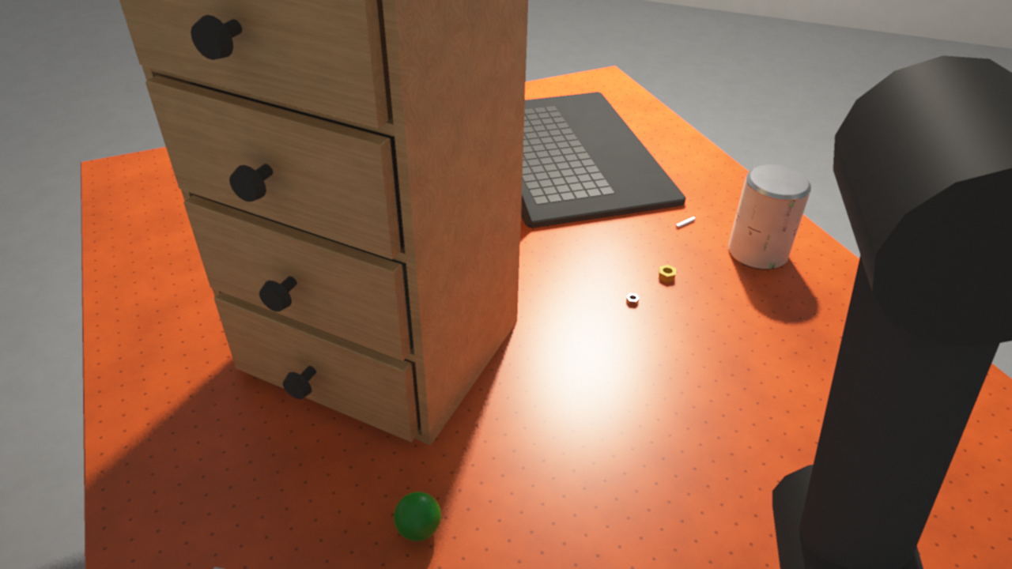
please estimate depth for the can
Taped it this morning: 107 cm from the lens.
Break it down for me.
Distance = 107.0 cm (as stated)
So the depth is 107.0 cm.
